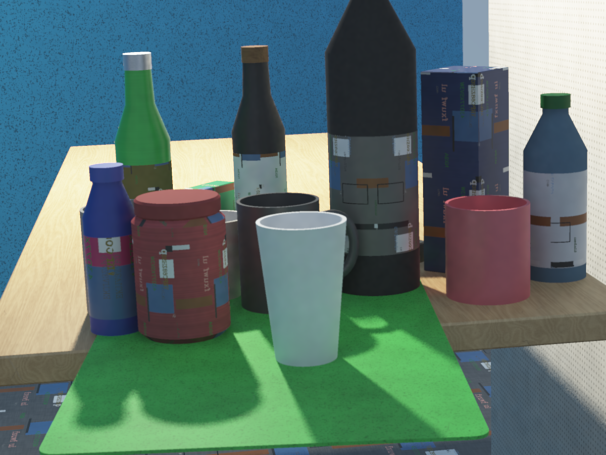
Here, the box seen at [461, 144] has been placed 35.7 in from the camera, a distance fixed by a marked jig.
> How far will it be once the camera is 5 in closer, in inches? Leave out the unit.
30.7
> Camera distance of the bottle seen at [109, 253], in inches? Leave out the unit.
30.9
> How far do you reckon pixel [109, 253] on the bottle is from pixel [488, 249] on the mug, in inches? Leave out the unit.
10.2
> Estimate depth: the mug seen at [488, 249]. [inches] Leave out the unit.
32.9
